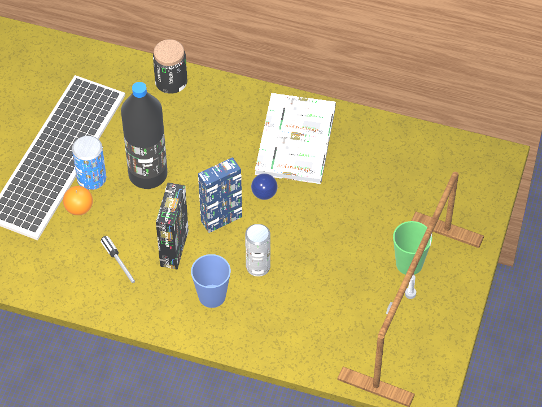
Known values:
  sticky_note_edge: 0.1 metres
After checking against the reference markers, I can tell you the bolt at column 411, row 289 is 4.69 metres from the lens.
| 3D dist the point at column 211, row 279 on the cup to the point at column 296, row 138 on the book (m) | 0.54 |
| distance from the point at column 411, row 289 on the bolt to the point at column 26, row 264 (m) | 1.1 |
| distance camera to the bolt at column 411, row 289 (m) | 4.69 |
